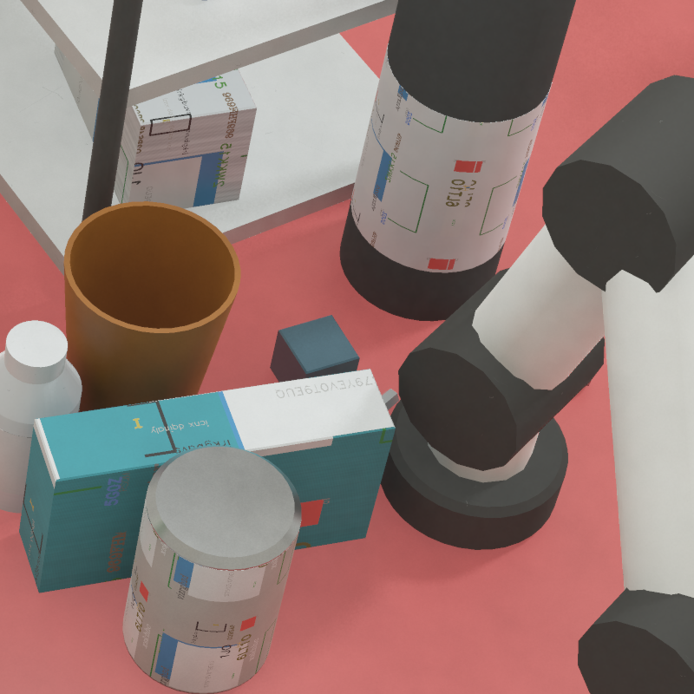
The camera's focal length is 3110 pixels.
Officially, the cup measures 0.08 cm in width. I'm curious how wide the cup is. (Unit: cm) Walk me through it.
0.08 cm can't be right, so I'll go by the picture.
Distance from the camera ≈ 154.2 cm
Edges: (65, 308), (232, 302)
Size in the image = √((232 − 65)² + (308 − 302)²) = 167 px
Physical size = distance from the camera × size in the image / focal length = 154.2 × 167 / 3110 = 8.3 cm
